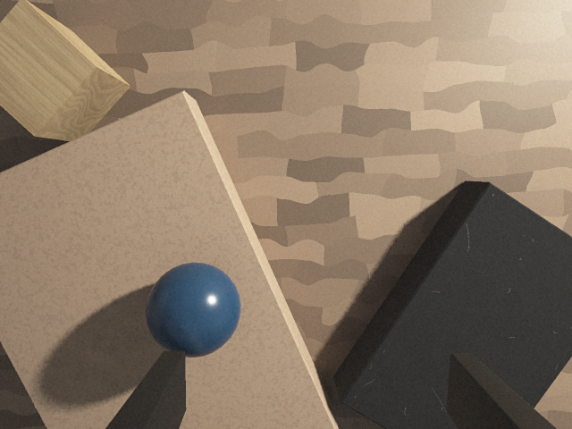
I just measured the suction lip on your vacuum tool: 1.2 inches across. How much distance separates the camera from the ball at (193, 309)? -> 6.1 inches
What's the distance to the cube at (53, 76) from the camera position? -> 6.8 inches
